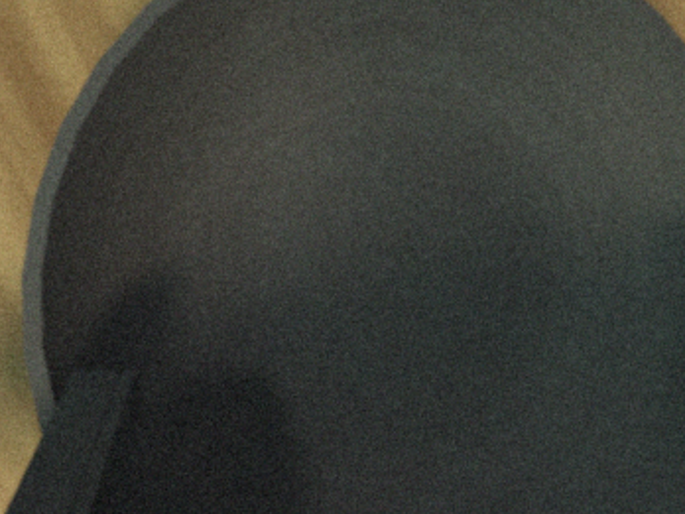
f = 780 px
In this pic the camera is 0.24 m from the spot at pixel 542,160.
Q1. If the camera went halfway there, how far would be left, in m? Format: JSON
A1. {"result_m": 0.12}

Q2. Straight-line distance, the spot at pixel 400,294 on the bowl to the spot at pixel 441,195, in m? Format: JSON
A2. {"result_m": 0.032}

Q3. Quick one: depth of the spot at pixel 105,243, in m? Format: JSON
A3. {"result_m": 0.196}

